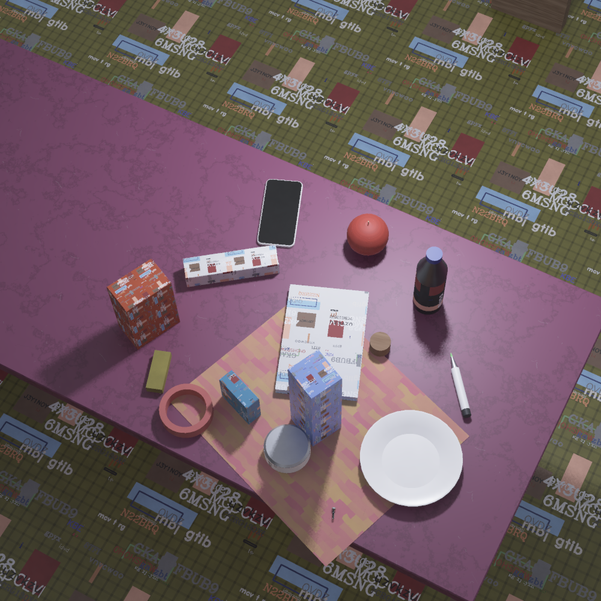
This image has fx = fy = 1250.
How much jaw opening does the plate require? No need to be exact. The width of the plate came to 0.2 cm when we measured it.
That 0.2 cm doesn't fit this picture. I'd estimate 0.2 m.
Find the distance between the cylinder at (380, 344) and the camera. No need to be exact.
2.4 m.
